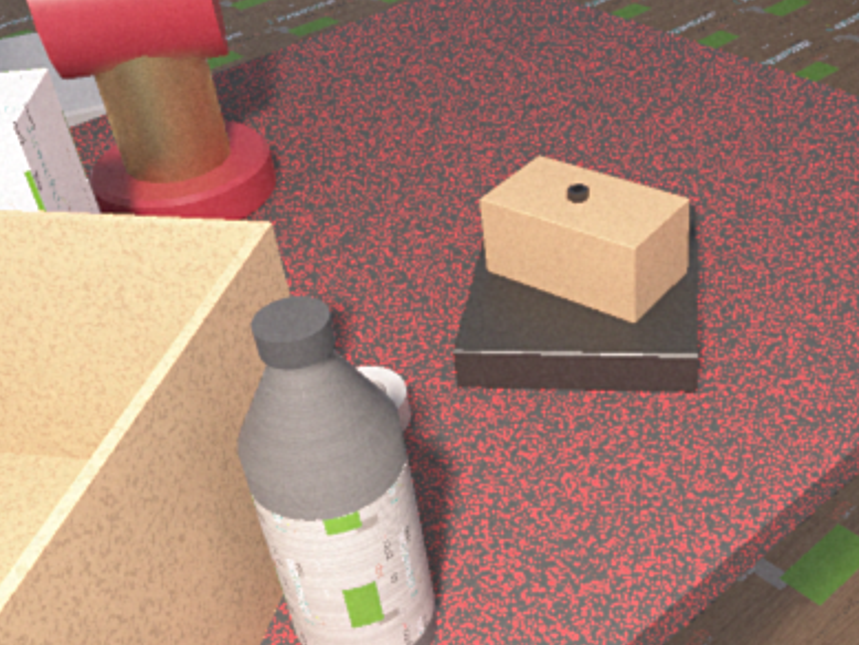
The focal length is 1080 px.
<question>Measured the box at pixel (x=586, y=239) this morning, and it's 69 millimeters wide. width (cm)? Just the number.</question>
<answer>6.9</answer>
